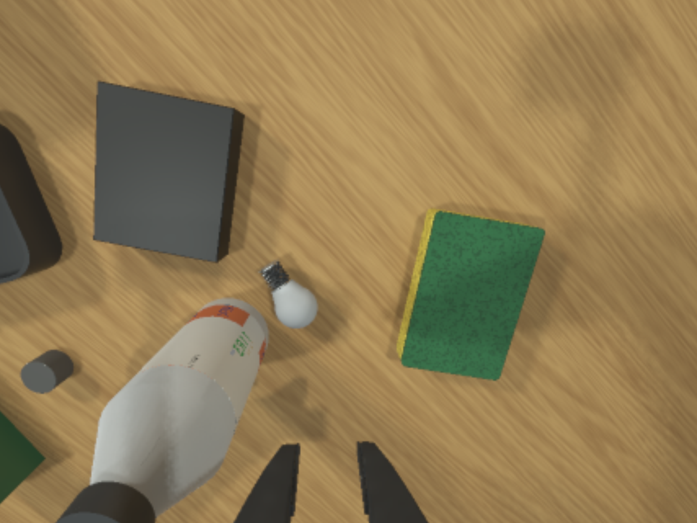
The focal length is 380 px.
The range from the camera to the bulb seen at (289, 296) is 25.9 centimetres.
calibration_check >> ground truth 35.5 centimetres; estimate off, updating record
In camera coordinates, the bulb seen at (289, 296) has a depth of 35.5 centimetres.
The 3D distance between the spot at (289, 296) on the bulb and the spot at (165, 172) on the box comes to 15.2 centimetres.
